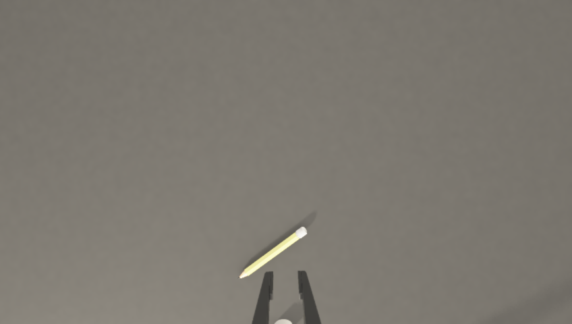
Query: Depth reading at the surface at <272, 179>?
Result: 12.5 in
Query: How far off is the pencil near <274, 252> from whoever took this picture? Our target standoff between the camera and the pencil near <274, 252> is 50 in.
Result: 13.6 in
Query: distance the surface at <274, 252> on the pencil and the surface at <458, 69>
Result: 10.4 in
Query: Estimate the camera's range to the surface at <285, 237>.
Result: 13.7 in
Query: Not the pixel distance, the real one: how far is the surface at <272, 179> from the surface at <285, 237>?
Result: 3.1 in
